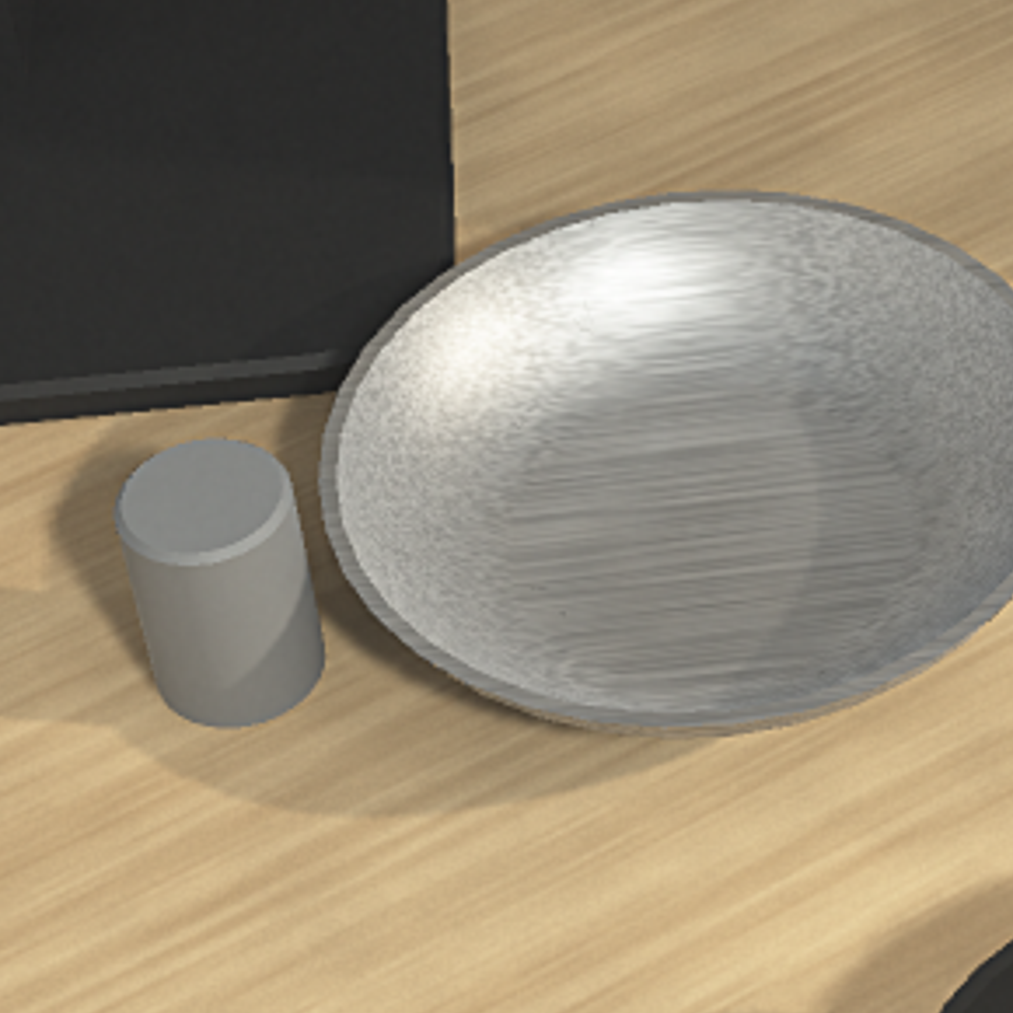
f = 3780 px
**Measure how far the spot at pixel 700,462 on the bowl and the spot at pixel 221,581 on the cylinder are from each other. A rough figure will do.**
4 in

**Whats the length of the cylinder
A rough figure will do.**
2 in

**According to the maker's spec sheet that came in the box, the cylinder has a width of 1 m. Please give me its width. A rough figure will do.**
That 1 m doesn't fit this picture. I'd estimate 1 in.

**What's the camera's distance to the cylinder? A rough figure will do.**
24 in

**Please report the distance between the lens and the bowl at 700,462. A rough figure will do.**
26 in

